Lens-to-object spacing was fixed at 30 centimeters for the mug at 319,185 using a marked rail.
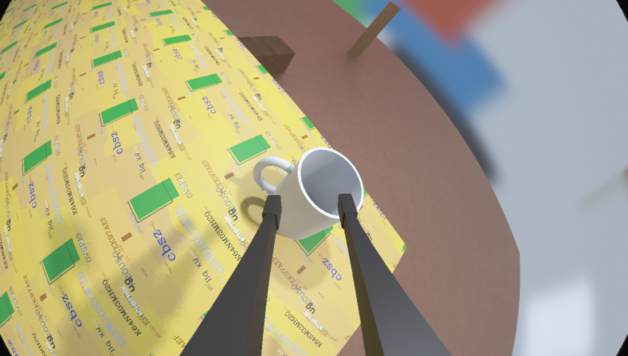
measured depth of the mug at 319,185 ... 30 centimeters
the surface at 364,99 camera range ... 201.7 centimeters
